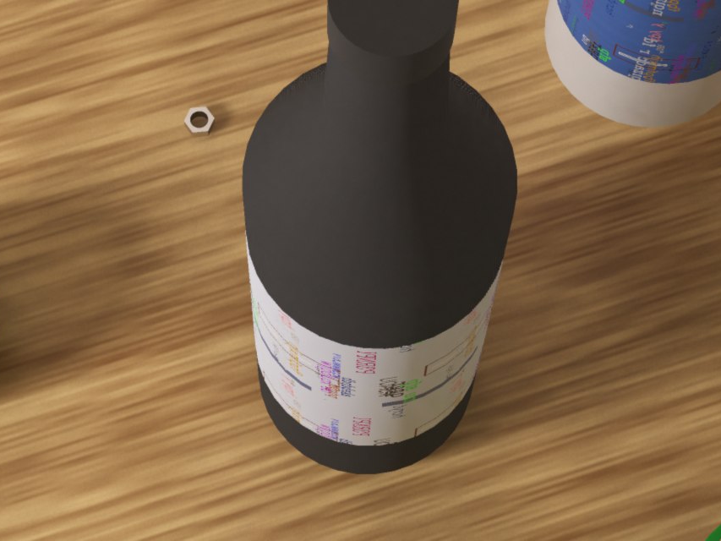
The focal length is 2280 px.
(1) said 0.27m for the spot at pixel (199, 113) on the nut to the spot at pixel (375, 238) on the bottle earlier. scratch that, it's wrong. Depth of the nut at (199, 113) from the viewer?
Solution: 0.83m
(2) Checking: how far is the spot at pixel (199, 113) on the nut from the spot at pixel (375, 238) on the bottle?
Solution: 0.25m
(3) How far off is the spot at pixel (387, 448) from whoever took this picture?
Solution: 0.759m
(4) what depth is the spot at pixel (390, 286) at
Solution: 0.608m
